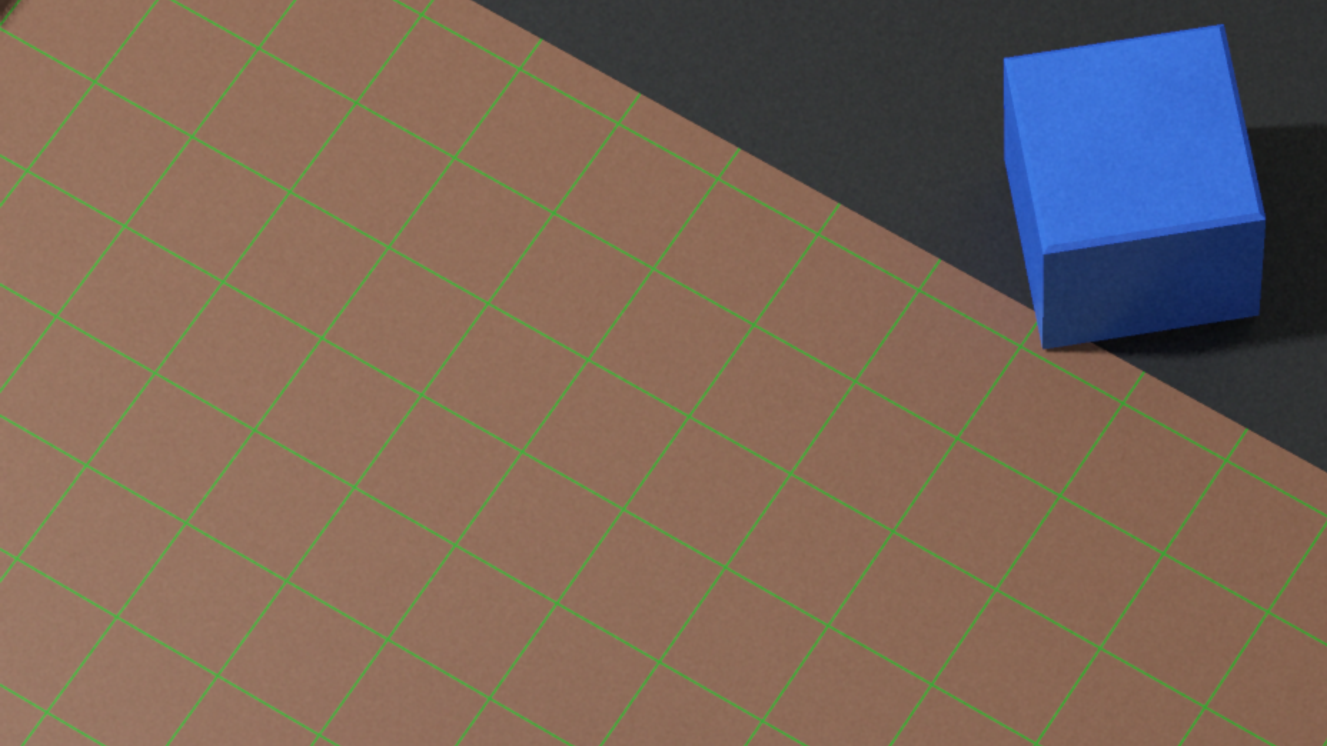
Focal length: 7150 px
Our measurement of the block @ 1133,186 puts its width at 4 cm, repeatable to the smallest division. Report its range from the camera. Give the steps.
Real span: about 4.0 cm (as stated)
Edges: (1014, 205), (1253, 167)
Apparent span = sqrt((1253 - 1014)^2 + (205 - 167)^2) = 242 px
Depth = focal length * real span / apparent span = 7150 * 4.0 / 242 = 118.2 cm
